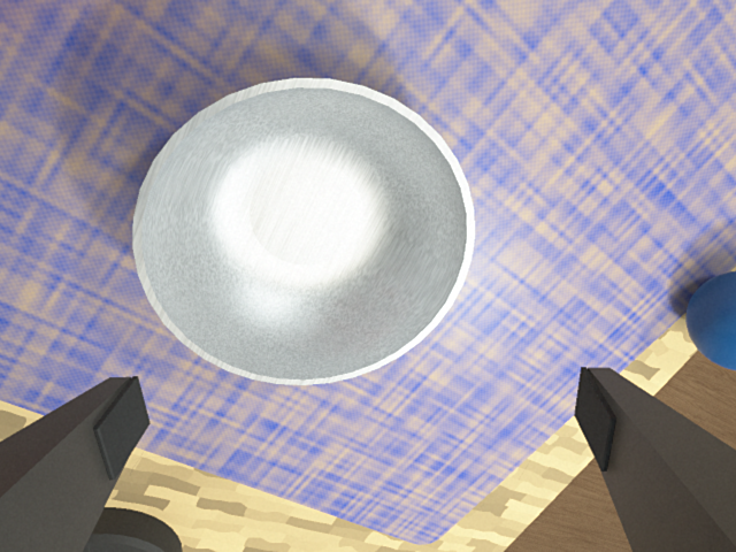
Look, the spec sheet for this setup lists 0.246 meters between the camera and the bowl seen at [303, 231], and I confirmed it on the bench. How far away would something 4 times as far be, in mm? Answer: 984 mm
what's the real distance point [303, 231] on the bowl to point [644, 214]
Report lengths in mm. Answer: 181 mm
